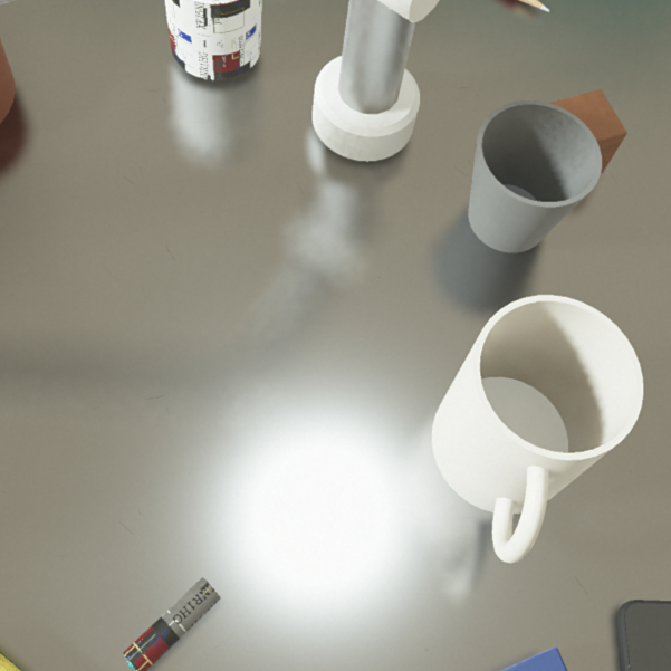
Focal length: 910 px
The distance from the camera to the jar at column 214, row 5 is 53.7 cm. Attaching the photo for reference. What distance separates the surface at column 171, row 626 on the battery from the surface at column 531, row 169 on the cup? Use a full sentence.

The surface at column 171, row 626 on the battery and the surface at column 531, row 169 on the cup are 34 cm apart.

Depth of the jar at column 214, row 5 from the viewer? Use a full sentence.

The distance from the camera to the jar at column 214, row 5 is 53.7 cm.

